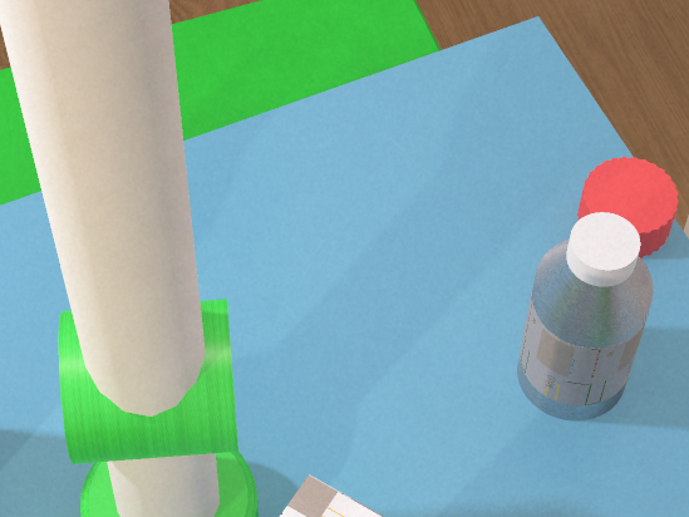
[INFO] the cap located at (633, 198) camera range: 35 inches
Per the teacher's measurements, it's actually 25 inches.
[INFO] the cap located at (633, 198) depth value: 25 inches
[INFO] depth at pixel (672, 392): 24 inches
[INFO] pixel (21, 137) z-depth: 26.3 inches
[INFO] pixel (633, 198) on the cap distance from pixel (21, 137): 9 inches
